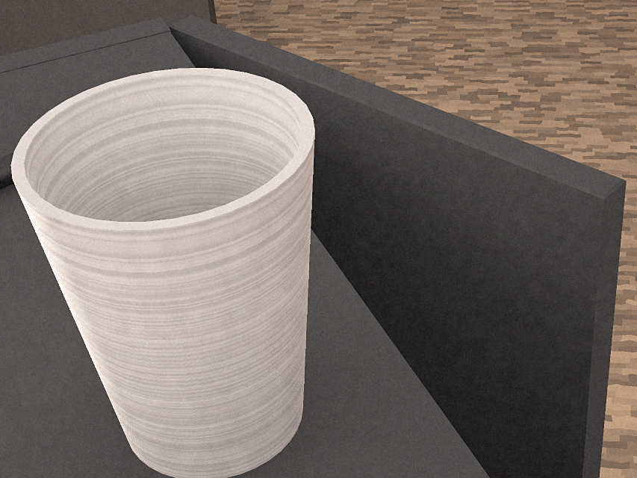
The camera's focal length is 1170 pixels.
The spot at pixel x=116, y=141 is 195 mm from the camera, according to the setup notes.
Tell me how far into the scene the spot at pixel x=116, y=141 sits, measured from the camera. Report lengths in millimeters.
195
